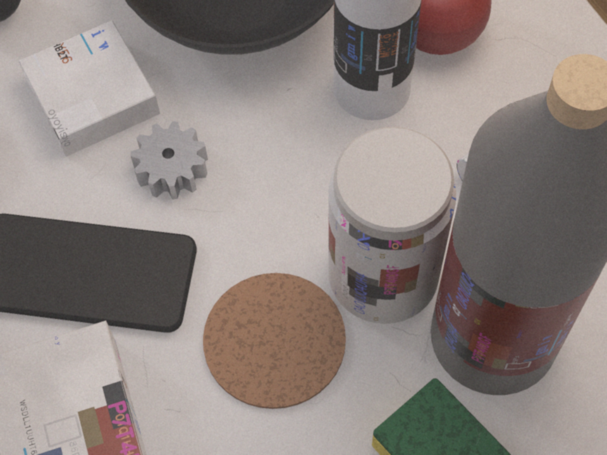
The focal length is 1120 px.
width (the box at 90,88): 0.08 m
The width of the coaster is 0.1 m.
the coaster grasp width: 0.1 m
